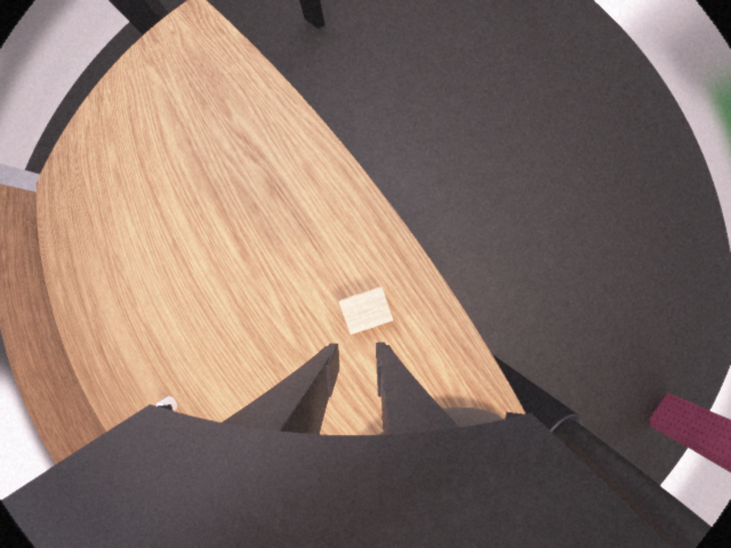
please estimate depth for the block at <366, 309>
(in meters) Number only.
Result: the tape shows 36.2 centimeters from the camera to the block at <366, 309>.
0.362

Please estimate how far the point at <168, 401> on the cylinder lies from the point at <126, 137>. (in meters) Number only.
0.619

